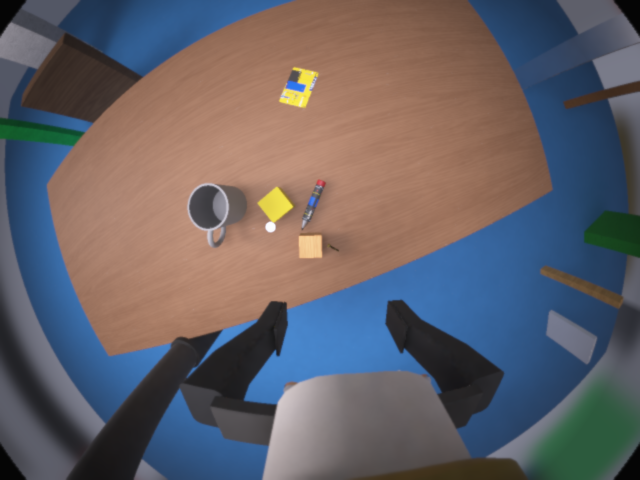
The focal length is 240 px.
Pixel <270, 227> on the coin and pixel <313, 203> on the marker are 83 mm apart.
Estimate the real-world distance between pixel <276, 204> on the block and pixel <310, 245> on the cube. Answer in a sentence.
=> Measured in 3D, the distance from pixel <276, 204> on the block to pixel <310, 245> on the cube is 80 mm.
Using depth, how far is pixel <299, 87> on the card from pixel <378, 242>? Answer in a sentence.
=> A string stretched from pixel <299, 87> on the card to pixel <378, 242> would measure 301 mm.
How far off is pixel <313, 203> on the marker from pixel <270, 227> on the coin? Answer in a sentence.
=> The straight-line distance between pixel <270, 227> on the coin and pixel <313, 203> on the marker is 83 mm.
